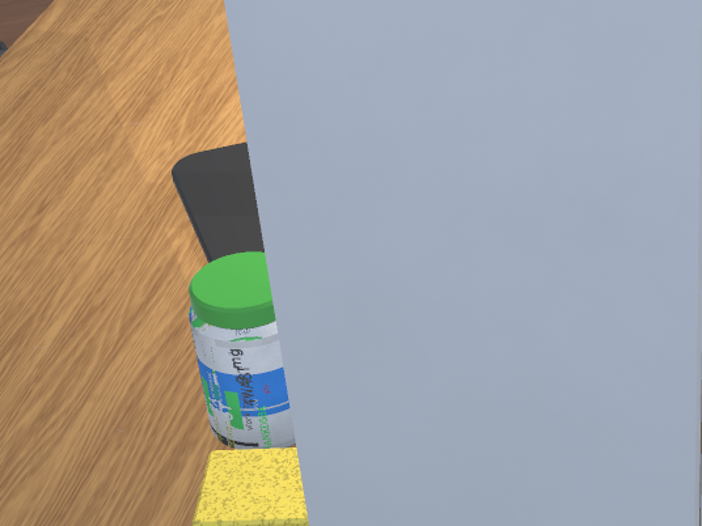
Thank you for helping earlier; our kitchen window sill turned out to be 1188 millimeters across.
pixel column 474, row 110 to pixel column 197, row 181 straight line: 771 millimeters
